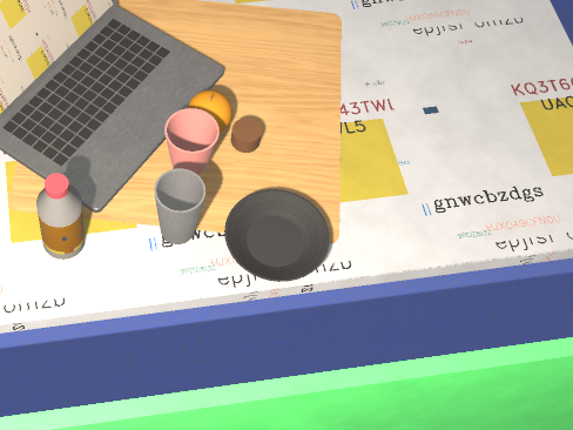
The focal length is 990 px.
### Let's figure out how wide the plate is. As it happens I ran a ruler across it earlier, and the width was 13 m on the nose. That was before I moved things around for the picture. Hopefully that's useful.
13 m can't be right. It looks like about 0.14 m.

